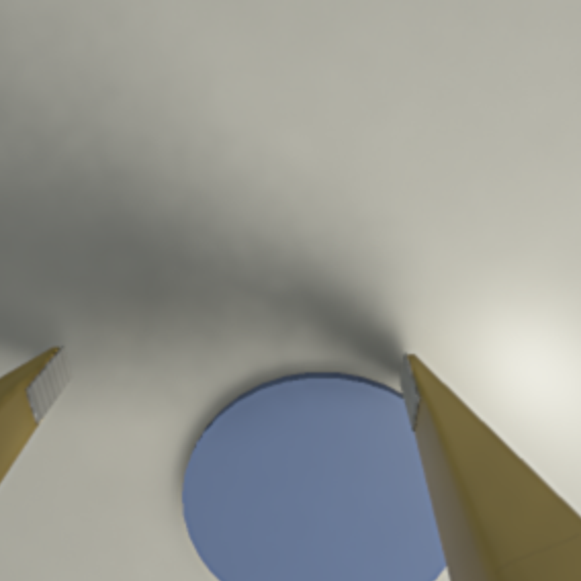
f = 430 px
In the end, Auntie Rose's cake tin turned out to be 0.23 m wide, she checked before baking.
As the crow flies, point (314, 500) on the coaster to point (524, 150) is 0.13 m.
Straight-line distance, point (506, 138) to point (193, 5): 0.09 m.
